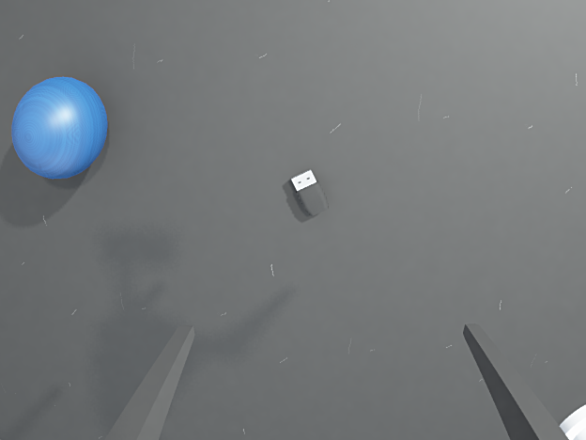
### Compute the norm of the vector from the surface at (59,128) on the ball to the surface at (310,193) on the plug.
approx. 16.2 cm

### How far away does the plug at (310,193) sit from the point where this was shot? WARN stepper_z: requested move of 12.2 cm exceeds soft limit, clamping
approx. 25.1 cm

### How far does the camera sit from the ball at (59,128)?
approx. 18.8 cm

